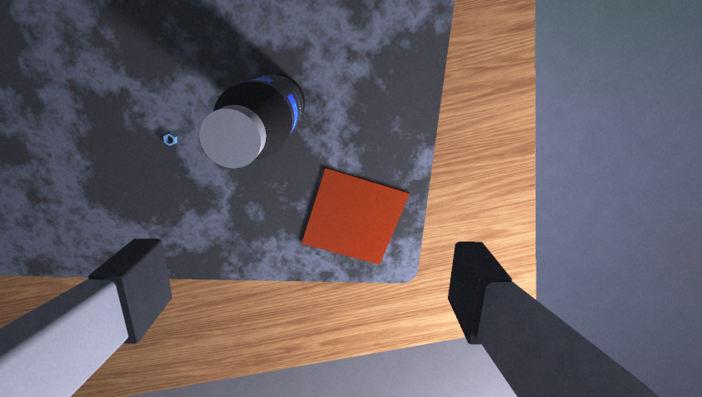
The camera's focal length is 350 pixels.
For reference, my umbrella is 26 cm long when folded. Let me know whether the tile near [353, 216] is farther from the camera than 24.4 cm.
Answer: yep
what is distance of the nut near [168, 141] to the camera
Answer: 31.3 cm
